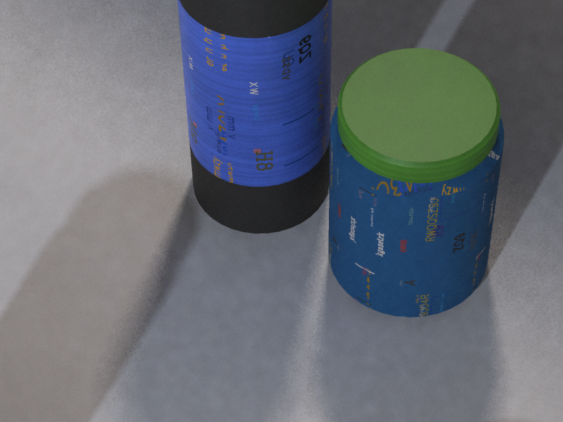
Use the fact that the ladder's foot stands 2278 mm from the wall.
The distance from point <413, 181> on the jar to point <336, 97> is 195 mm.
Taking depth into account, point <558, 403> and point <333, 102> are 232 mm apart.
